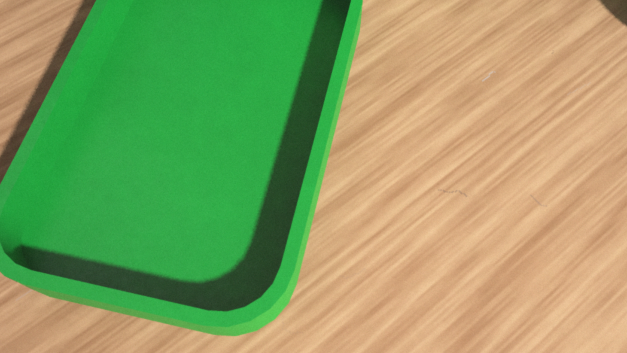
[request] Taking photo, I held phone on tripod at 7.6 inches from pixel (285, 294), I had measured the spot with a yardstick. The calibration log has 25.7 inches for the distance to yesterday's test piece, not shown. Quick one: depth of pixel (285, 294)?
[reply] 7.6 inches
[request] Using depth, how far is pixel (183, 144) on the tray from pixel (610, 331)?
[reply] About 7.3 inches
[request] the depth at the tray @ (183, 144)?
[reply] About 9.2 inches
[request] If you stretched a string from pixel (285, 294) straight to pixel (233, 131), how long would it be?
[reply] About 3.1 inches
